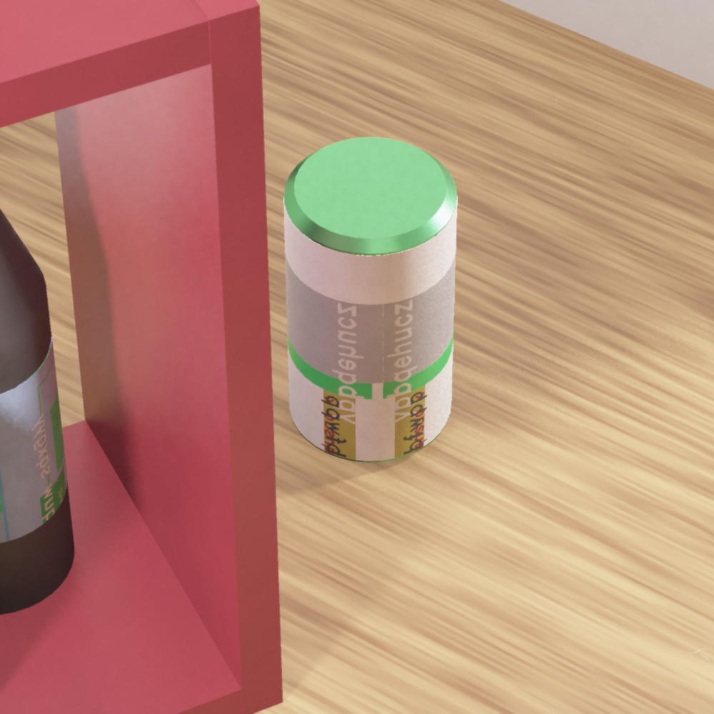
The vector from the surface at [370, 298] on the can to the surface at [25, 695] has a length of 0.196 m.
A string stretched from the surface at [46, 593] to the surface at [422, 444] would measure 0.169 m.
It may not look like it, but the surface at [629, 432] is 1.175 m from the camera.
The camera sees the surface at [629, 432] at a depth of 1.175 m.
